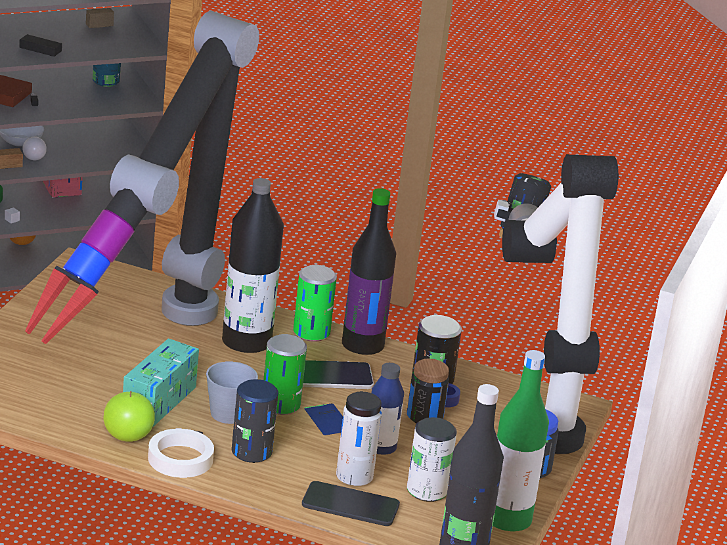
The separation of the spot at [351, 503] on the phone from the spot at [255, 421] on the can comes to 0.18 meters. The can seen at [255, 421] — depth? 3.22 meters
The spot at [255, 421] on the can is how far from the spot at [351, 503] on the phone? 0.18 meters
